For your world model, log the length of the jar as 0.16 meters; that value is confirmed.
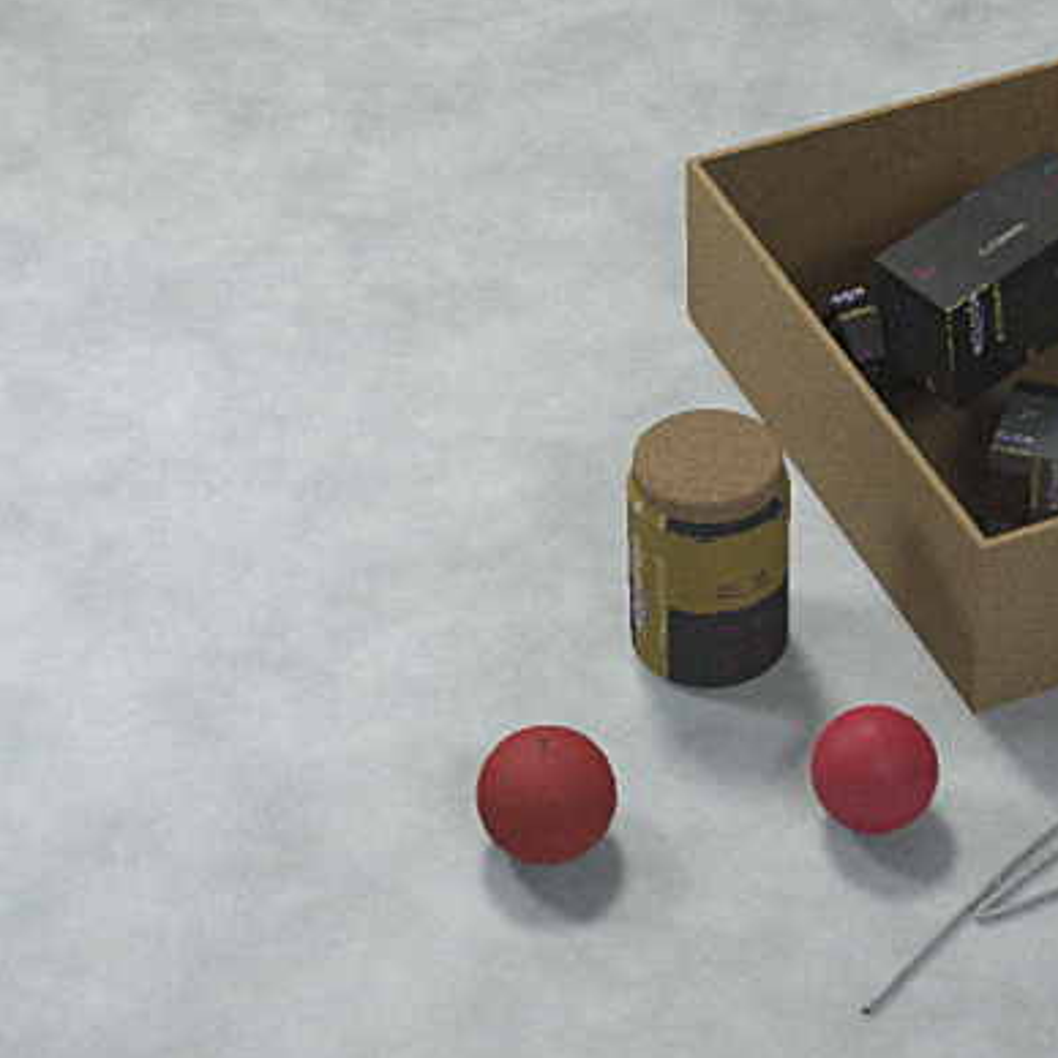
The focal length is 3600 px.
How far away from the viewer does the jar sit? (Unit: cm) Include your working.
Actual size = 16.0 cm (as stated)
Opposite edges: (708, 410), (708, 688)
Size in the image = 688 - 410 = 278 px
Distance from the camera = focal length * actual size / size in the image = 3600 * 16.0 / 278 = 207.2 cm
